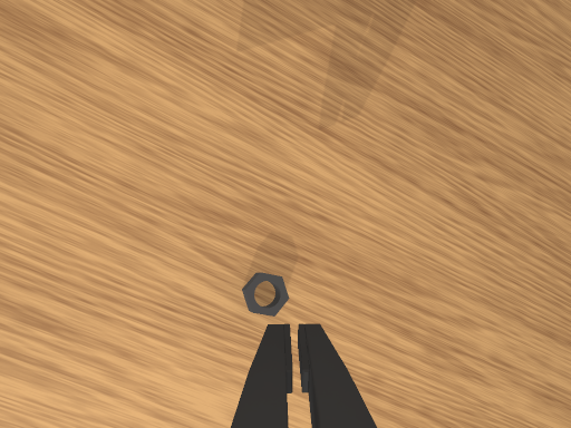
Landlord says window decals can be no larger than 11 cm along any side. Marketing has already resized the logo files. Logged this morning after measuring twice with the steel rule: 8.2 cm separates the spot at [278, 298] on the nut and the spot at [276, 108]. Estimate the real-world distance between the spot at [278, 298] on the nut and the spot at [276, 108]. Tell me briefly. From what you told me, 8.2 cm.
